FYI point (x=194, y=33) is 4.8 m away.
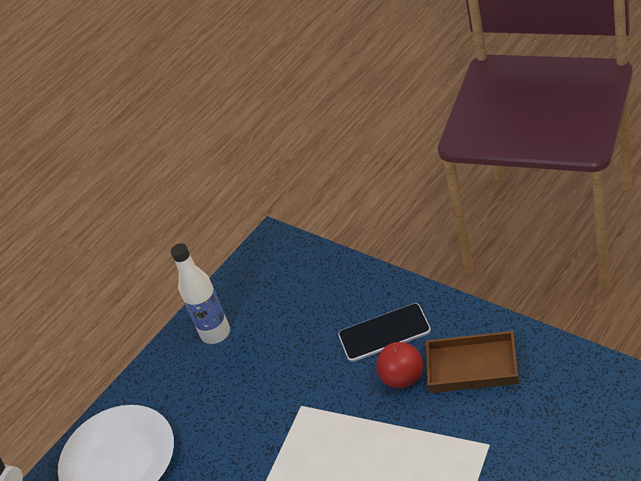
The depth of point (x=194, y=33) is 4.8 m.
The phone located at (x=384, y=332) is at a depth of 2.28 m.
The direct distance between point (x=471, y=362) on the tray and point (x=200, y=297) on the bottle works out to 0.54 m.
